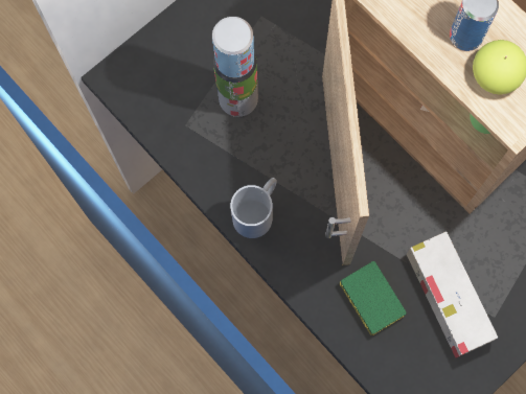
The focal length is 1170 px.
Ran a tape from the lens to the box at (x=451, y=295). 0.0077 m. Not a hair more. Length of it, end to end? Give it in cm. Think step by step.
0.0077 m can't be right, so I'll go by the picture.
Depth ≈ 206.2 cm
Endpoints: (425, 241), (476, 347)
Apparent size = √((476 − 425)² + (347 − 241)²) = 118 px
Actual size = depth × apparent size ÷ focal length = 206.2 × 118 ÷ 1170 = 20.8 cm
